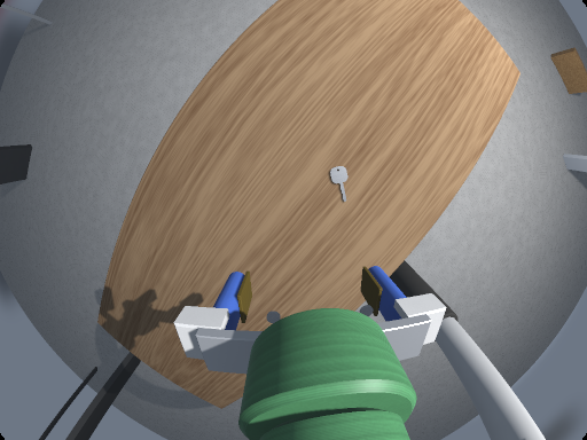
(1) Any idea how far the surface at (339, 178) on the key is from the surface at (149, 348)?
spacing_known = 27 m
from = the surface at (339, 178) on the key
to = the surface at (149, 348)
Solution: It looks closer to 26.9 in, so I'd double-check that 27 m.
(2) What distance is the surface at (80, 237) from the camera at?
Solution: 45 in
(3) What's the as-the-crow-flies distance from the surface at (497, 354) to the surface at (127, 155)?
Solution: 139.5 in
